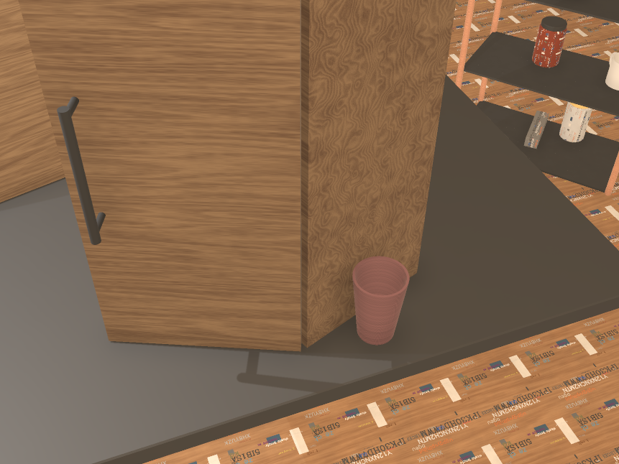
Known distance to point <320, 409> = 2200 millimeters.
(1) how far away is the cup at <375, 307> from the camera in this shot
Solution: Roughly 1075 millimeters
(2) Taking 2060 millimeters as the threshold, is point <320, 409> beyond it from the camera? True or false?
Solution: True
